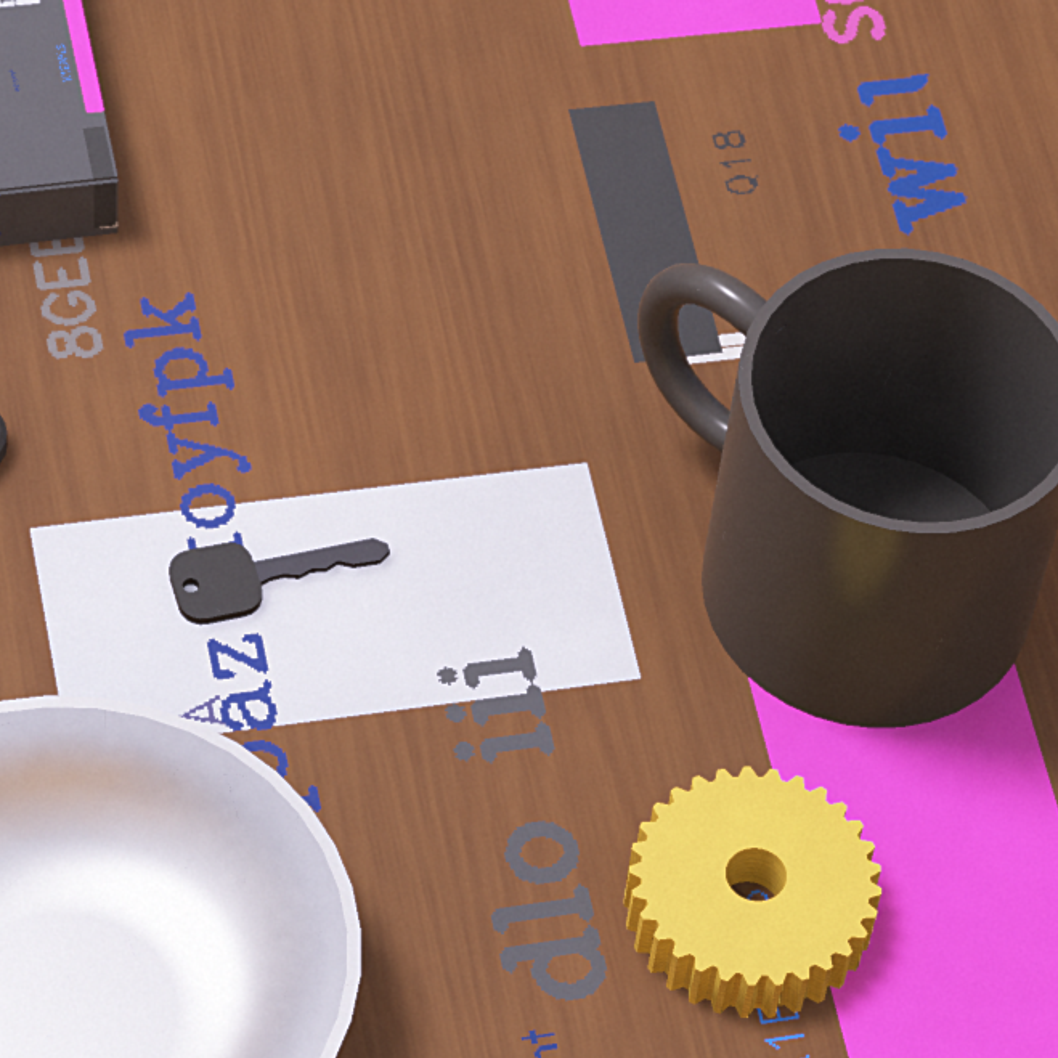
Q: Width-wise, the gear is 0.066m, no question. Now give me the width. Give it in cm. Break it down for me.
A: Real span ≈ 6.6 cm (from the question)
So the width is 6.6 cm.
